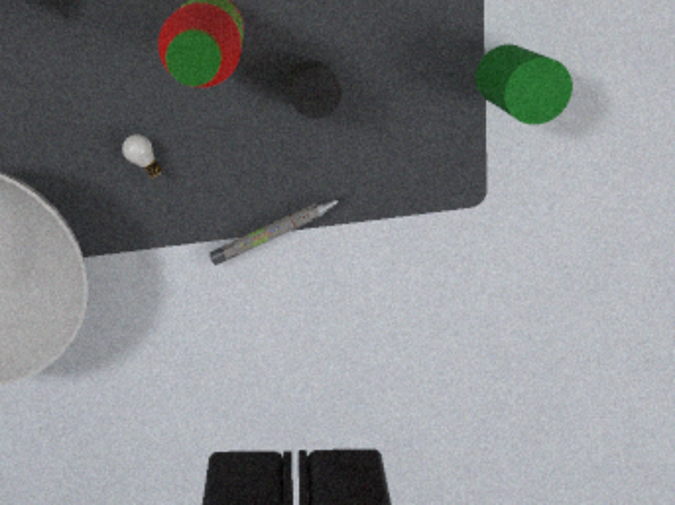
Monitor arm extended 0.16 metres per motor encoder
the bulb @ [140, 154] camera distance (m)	0.503
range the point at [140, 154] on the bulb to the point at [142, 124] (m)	0.029
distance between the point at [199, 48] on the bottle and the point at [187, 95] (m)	0.168
